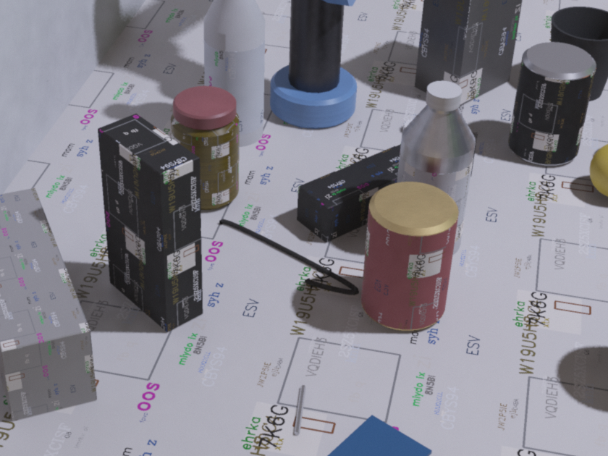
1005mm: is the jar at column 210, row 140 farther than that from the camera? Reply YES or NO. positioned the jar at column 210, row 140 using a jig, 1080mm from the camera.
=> YES.
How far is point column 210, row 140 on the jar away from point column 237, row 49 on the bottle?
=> I get 124mm.
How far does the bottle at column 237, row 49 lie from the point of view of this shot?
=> It's 1157mm away.
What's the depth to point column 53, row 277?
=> The depth is 929mm.
